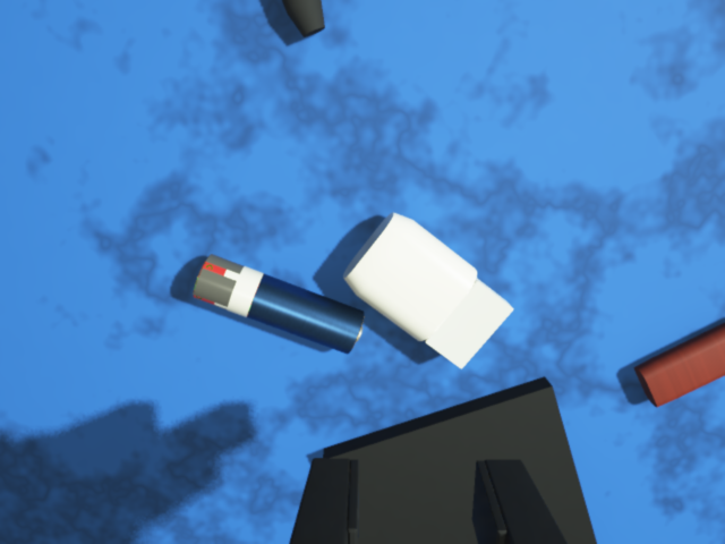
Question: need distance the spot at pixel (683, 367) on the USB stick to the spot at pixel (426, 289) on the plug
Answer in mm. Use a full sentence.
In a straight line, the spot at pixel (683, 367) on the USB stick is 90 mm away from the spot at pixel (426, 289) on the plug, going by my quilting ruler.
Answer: The spot at pixel (683, 367) on the USB stick and the spot at pixel (426, 289) on the plug are 90 mm apart.

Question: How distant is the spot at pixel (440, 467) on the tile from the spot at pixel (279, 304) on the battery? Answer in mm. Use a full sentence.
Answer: A string stretched from the spot at pixel (279, 304) on the battery to the spot at pixel (440, 467) on the tile would measure 78 mm.

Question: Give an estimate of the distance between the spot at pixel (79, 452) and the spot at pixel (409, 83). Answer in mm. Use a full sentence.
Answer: The direct distance between the spot at pixel (79, 452) and the spot at pixel (409, 83) works out to 162 mm.

